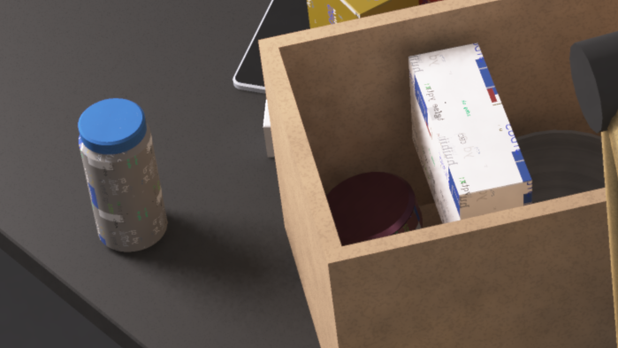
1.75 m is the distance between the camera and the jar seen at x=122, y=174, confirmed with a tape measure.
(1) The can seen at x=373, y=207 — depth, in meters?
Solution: 1.73 m
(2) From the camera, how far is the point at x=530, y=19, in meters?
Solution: 1.71 m
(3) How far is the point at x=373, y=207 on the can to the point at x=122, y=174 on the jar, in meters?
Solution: 0.17 m
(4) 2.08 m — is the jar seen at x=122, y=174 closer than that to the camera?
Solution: yes
